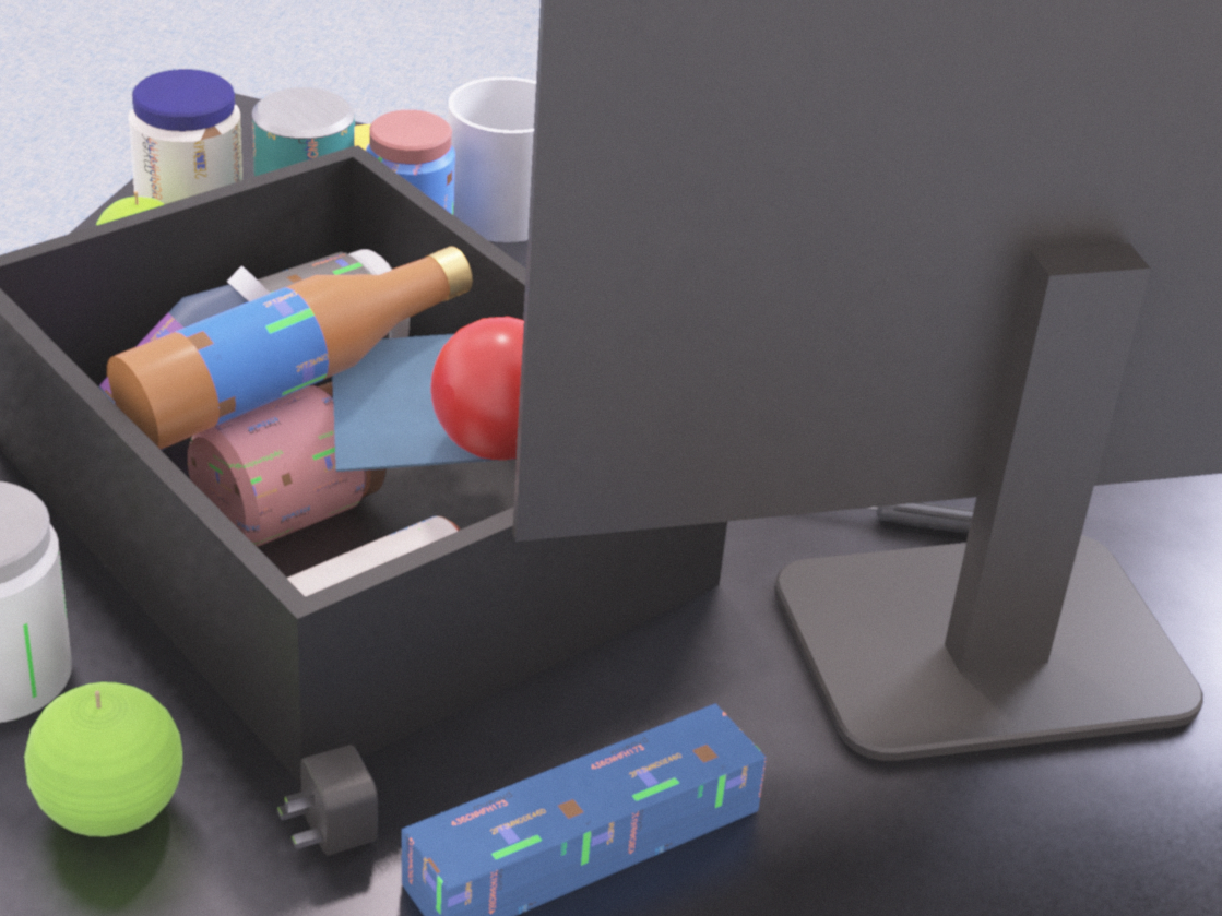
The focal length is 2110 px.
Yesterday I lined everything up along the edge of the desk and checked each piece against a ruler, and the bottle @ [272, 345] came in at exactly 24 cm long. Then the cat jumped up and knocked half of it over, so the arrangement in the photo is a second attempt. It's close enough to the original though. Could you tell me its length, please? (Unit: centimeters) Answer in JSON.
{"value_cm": 24}

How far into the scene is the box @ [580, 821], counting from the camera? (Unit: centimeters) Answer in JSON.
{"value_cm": 109.5}

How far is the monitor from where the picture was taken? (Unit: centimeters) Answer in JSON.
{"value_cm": 111.5}

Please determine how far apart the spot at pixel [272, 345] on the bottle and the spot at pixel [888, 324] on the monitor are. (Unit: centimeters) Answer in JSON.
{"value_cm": 37.2}

